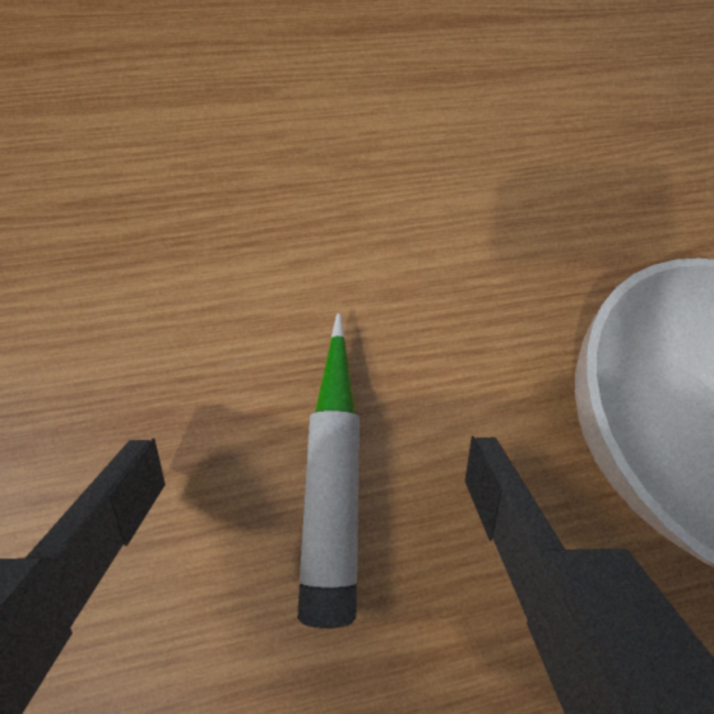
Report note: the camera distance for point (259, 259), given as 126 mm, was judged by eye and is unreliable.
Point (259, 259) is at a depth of 172 mm.
